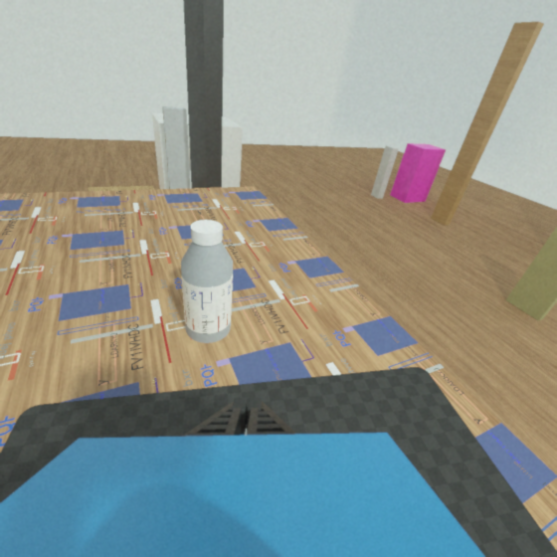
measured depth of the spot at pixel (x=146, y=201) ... 65.9 cm.
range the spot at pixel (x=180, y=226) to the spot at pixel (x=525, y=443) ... 135.6 cm.
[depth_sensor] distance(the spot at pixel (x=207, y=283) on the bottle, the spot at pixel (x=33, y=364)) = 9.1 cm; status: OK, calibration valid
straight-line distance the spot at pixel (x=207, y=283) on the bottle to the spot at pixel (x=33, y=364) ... 9.1 cm.
